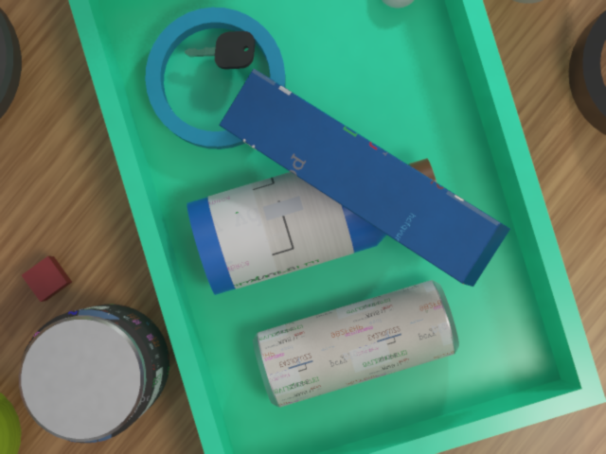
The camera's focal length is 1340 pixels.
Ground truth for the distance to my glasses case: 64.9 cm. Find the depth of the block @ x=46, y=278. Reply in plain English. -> Roughly 92.5 cm from the viewpoint.
